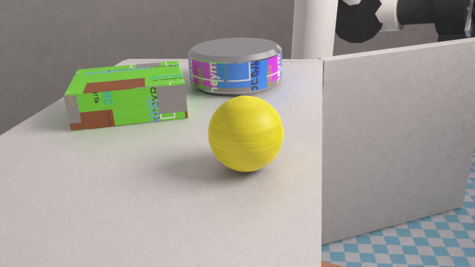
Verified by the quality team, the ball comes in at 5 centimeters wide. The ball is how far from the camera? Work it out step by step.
Real size = 5.0 cm (your figure)
Edge pixels: (207, 133), (283, 133)
Size in pixels = 283 - 207 = 76 px
Focal length ≈ 440 px
Distance from the camera = focal length · real size / size in pixels = 440 · 5.0 / 76 = 28.9 cm
